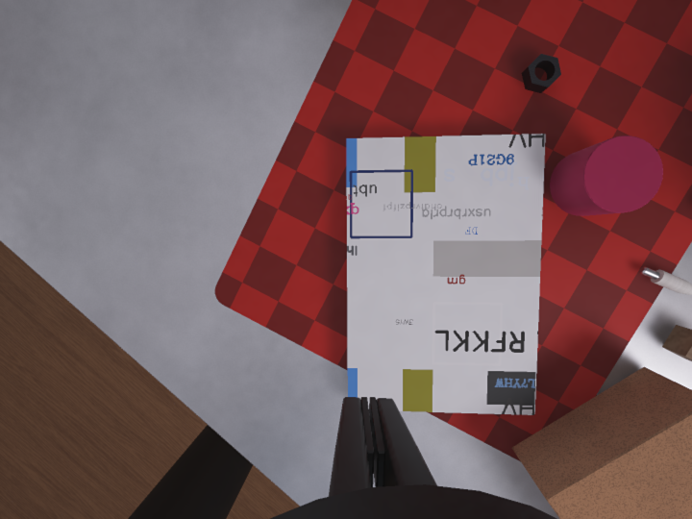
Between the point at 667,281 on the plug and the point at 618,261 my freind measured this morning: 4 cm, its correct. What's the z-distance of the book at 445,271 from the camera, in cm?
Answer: 31.8 centimetres
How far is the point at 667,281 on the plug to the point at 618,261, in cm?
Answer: 4 centimetres
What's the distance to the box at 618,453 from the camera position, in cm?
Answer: 27.3 centimetres
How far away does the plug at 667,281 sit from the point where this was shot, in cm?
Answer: 31.1 centimetres
